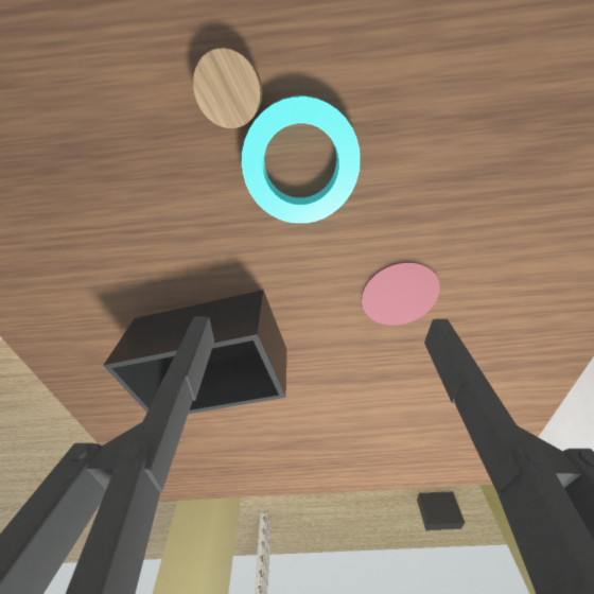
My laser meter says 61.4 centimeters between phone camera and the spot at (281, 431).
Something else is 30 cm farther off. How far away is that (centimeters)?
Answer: 91.4
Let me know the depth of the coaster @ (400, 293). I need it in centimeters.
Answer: 41.1
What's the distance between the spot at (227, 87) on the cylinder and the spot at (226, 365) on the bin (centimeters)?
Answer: 36.2
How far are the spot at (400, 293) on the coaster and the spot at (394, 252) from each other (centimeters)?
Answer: 6.2
